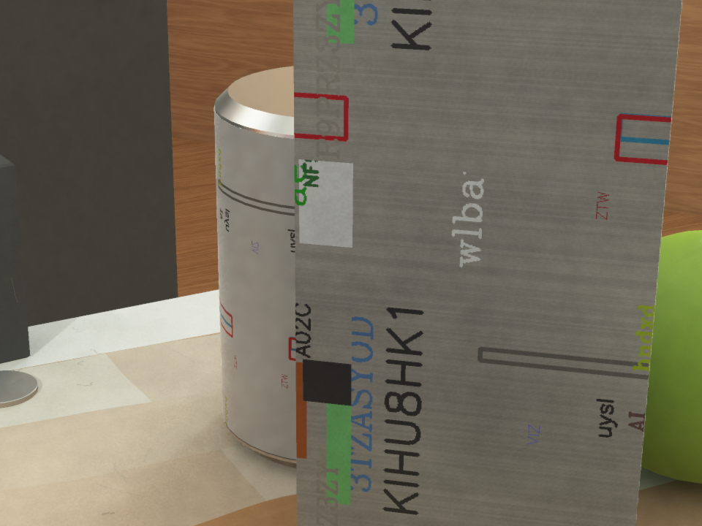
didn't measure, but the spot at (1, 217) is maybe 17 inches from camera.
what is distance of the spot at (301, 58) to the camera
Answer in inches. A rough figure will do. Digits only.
14
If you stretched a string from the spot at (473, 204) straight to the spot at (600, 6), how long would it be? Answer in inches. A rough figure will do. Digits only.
2
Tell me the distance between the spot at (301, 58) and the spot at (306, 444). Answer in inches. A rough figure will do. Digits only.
4
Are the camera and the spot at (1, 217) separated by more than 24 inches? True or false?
false
